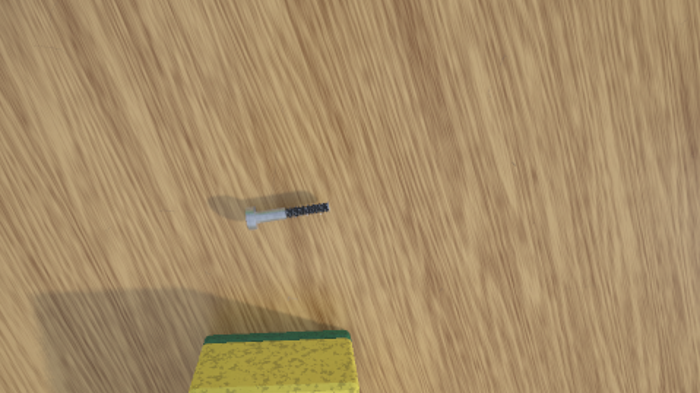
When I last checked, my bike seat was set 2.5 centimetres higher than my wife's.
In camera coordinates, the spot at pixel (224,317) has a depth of 23.2 centimetres.
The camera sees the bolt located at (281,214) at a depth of 21.3 centimetres.
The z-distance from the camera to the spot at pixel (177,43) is 19.8 centimetres.
